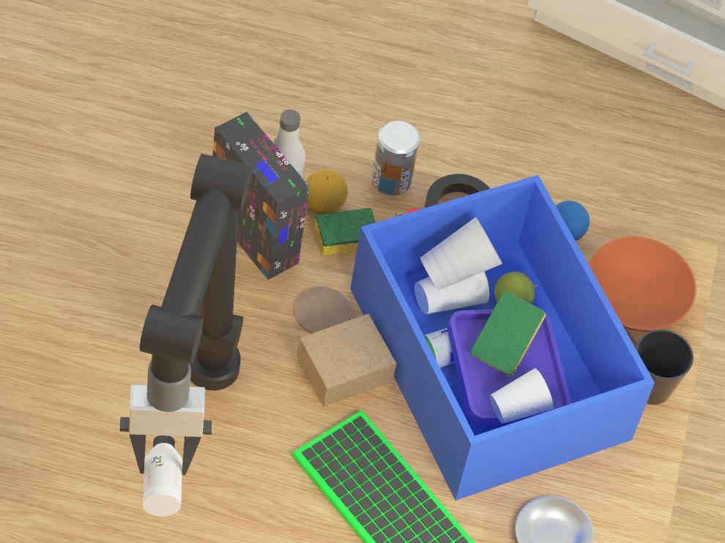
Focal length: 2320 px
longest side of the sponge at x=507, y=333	0.11 m.
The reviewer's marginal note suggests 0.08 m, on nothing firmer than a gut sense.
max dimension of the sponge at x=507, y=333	0.11 m.
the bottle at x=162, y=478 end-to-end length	0.12 m.
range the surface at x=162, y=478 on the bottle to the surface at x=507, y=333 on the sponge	0.61 m.
